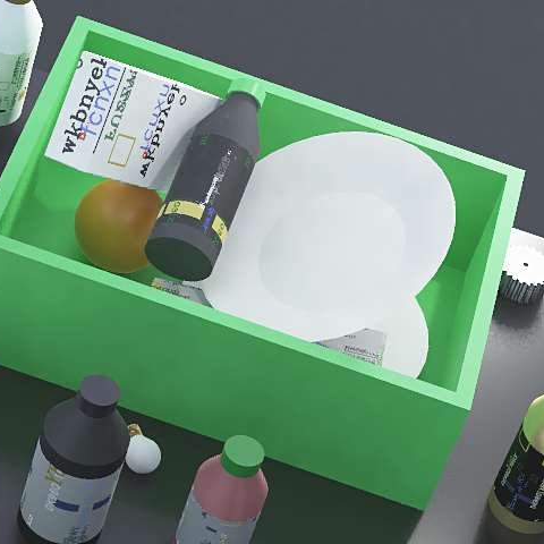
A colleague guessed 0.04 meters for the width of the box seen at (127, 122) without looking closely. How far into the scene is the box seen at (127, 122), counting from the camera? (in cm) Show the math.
Actual size ≈ 8.7 cm
Edges: (114, 179), (153, 74)
Size in pixels = √((153 − 114)² + (179 − 74)²) = 112 px
Focal length ≈ 2590 px
Distance = focal length × actual size / size in pixels = 2590 × 8.7 / 112 = 201.2 cm
